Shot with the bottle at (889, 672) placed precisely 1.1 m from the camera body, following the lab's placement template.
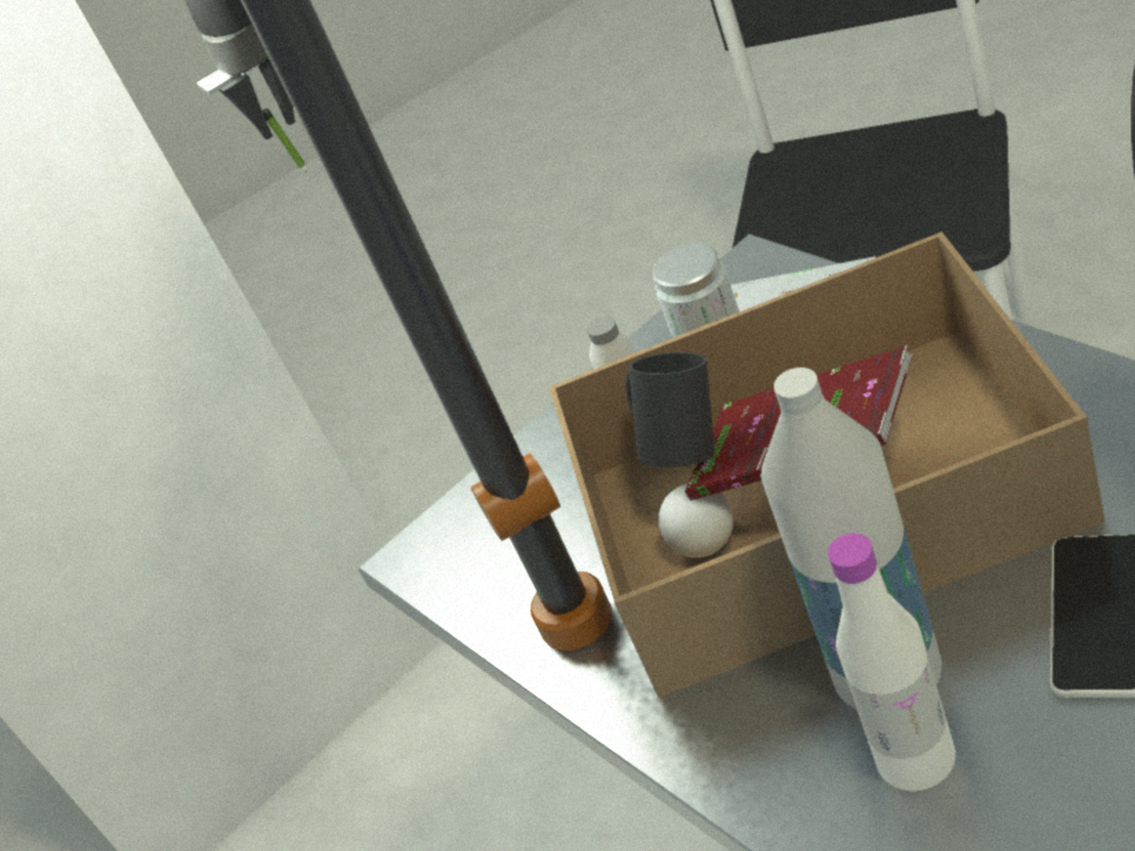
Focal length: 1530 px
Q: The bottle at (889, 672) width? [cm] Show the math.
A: Depth ≈ 110.0 cm (your figure)
Endpoints: (846, 674), (925, 648)
Size in the image = sqrt((925 - 846)^2 + (674 - 648)^2) = 83 px
Actual size = depth * size in the image / focal length = 110.0 * 83 / 1530 = 6.0 cm
